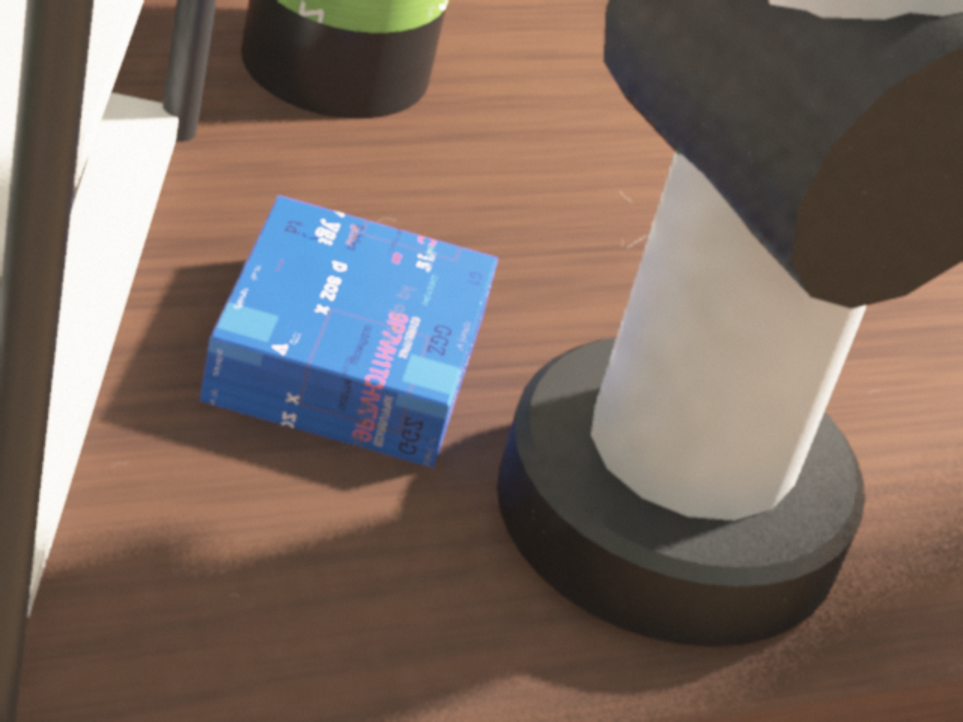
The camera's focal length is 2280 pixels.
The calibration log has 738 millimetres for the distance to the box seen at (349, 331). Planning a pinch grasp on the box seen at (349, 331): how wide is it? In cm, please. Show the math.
Depth ≈ 73.8 cm (from the question)
Endpoints: (230, 295), (467, 363)
Size in the image = √((467 − 230)² + (363 − 295)²) = 247 px
Actual size = depth × size in the image ÷ focal length = 73.8 × 247 ÷ 2280 = 8.0 cm
